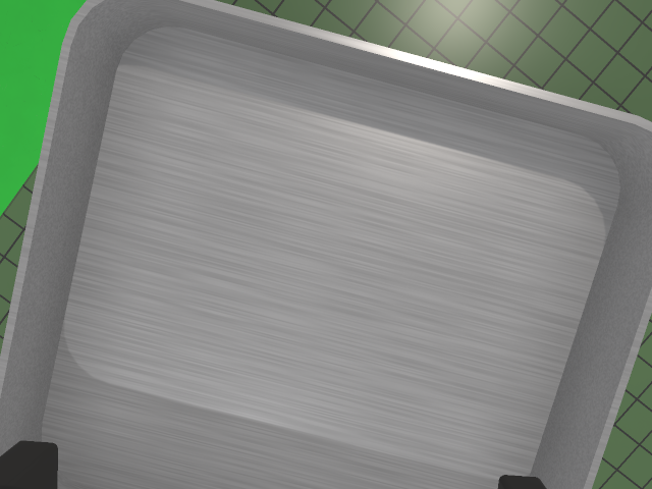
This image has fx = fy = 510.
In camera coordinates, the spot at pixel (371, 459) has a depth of 28.9 centimetres.
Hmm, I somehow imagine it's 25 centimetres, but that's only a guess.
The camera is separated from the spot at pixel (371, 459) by 28.9 centimetres.
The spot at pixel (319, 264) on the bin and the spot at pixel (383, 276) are 3.5 centimetres apart.
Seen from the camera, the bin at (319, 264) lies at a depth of 27.7 centimetres.
